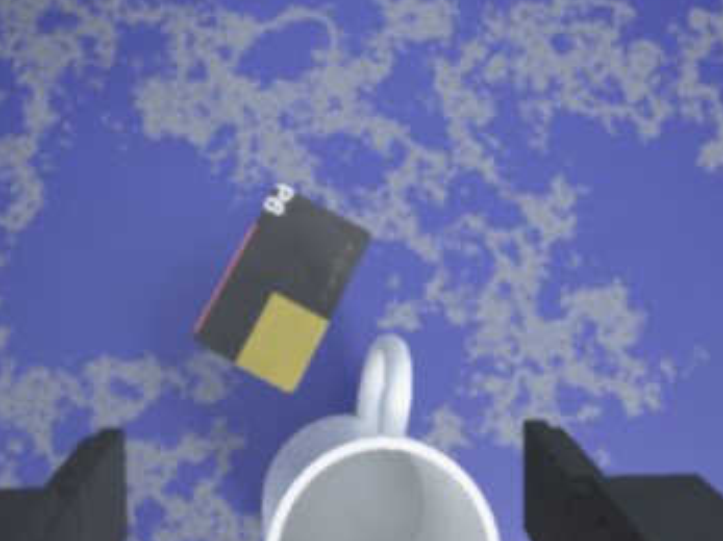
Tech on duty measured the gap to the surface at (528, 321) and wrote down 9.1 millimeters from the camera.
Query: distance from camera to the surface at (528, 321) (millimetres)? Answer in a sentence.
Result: That 9.1 millimeters doesn't fit this picture. I'd estimate 389 millimeters.
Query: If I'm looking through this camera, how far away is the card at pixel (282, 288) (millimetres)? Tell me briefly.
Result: Maybe 373 millimeters.
